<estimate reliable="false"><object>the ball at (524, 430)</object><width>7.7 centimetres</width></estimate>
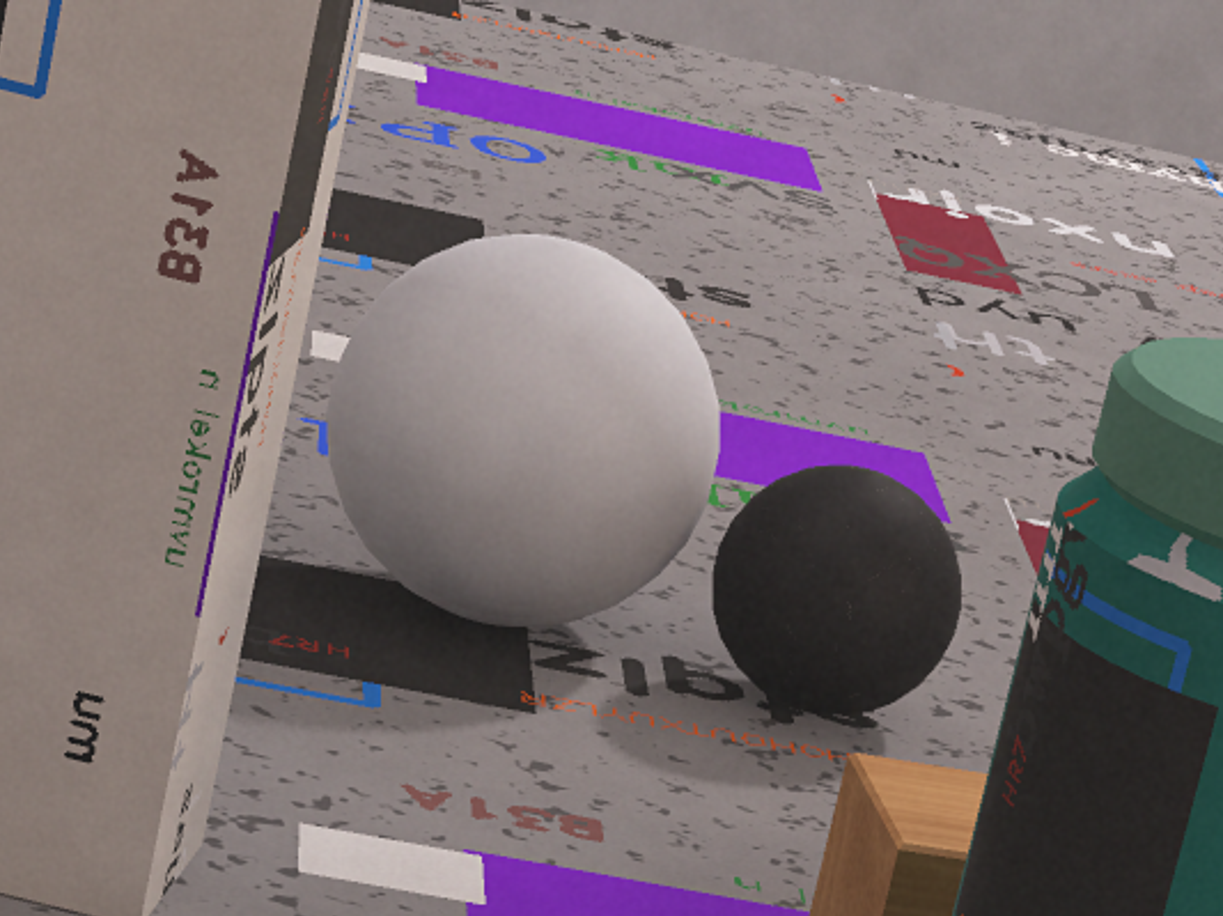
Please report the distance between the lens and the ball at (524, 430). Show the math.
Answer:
Physical span: about 6.5 cm
Endpoints: (383, 290), (662, 570)
Span in the image = sqrt((662 - 383)^2 + (570 - 290)^2) = 395 px
Focal length: about 5020 px
Distance from the camera = focal length * physical span / span in the image = 5020 * 6.5 / 395 = 82.6 cm
